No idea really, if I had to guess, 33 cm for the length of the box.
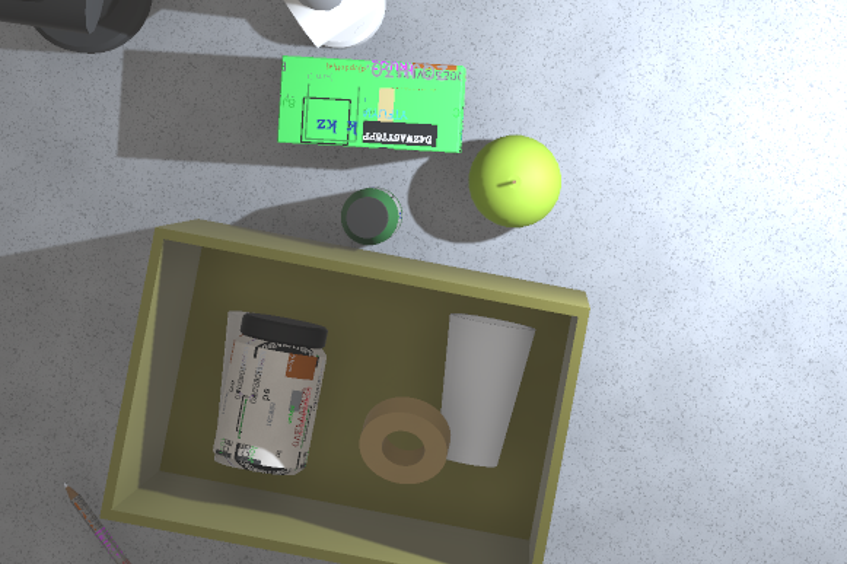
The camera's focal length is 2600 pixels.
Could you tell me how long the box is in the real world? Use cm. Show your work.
Depth ≈ 190.9 cm
Edges: (281, 98), (462, 109)
Span in the image = √((462 - 281)² + (109 - 98)²) = 181 px
Physical span = depth × span in the image / focal length = 190.9 × 181 / 2600 = 13.3 cm
